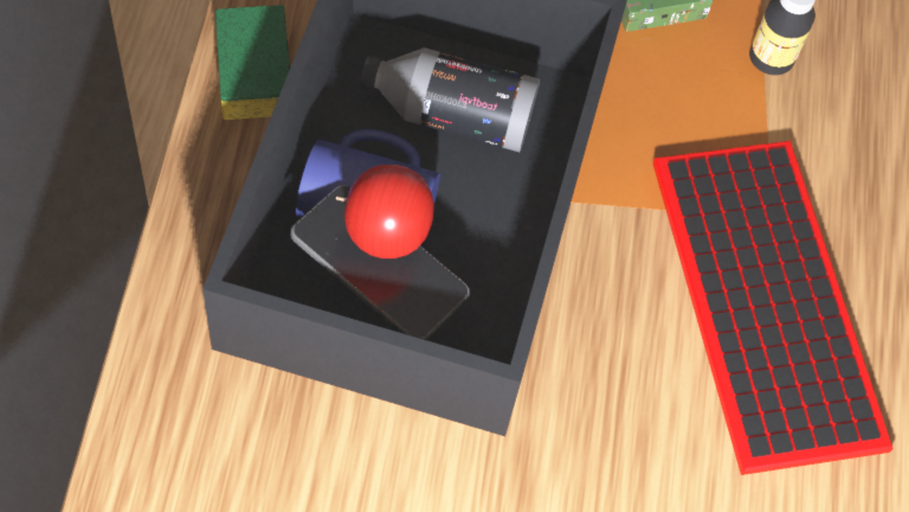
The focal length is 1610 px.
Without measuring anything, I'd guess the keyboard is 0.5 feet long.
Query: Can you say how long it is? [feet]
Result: roughly 1 foot
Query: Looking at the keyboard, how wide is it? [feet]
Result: roughly 0.4 feet
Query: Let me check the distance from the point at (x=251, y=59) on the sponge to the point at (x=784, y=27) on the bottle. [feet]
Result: roughly 1.6 feet
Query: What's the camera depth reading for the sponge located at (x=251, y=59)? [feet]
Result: roughly 4.8 feet
